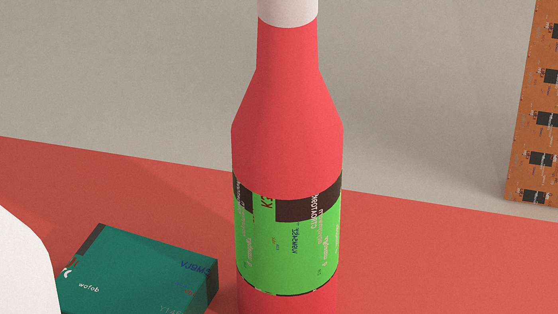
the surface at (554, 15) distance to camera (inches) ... 70.5
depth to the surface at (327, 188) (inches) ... 24.7
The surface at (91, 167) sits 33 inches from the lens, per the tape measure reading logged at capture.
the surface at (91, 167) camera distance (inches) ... 33
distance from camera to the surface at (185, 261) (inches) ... 28.7
